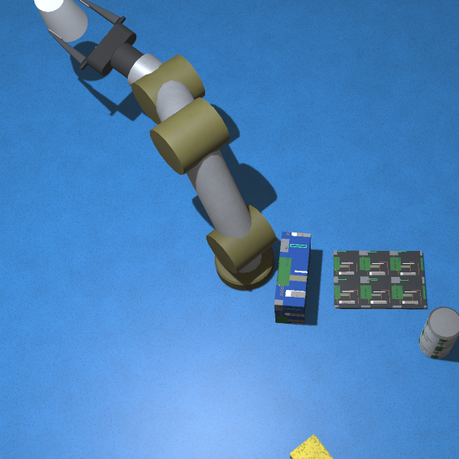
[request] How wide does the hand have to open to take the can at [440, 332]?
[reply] The span of the can at [440, 332] from edge to edge is 0.06 m.
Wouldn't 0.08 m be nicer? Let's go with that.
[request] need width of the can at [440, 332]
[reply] The can at [440, 332] measures 0.06 m across.
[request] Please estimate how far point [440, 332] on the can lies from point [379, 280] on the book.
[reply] Measured in 3D, the distance from point [440, 332] on the can to point [379, 280] on the book is 0.21 m.
